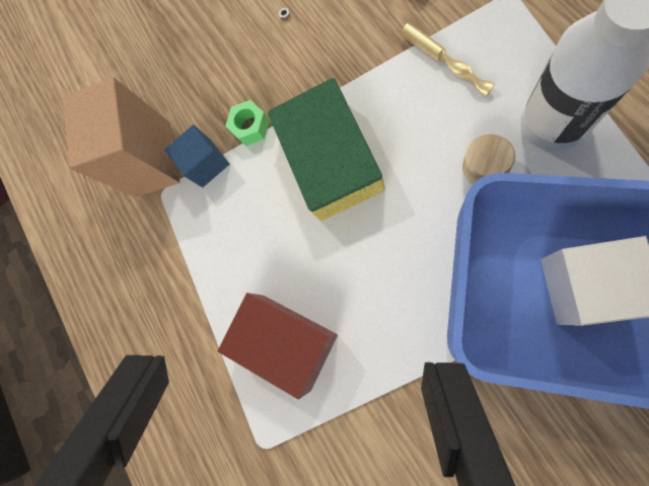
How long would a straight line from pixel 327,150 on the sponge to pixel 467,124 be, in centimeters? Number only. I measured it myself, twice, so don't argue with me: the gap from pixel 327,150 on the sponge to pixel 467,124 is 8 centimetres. 8
